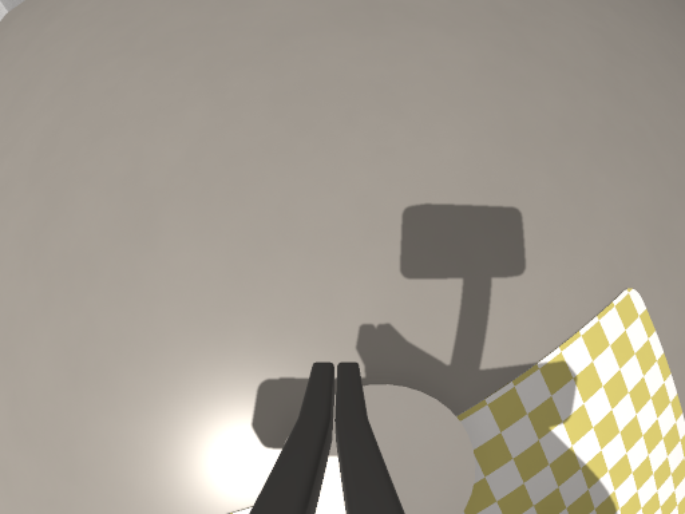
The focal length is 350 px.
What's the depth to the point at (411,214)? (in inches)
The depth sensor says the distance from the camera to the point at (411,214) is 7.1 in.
7.1 in
